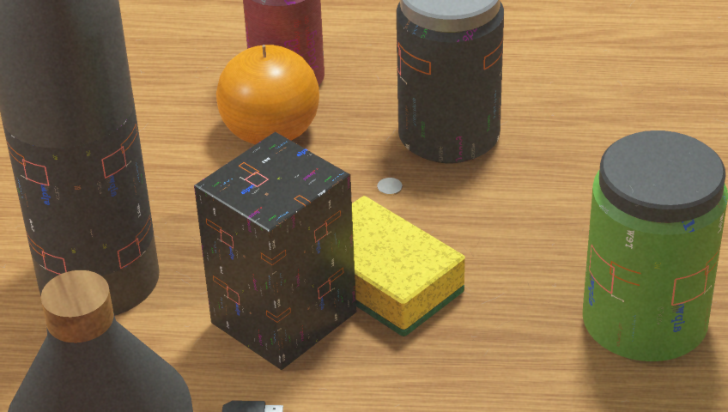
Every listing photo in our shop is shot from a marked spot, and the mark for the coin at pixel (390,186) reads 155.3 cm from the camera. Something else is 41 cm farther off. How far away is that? 196.3 cm
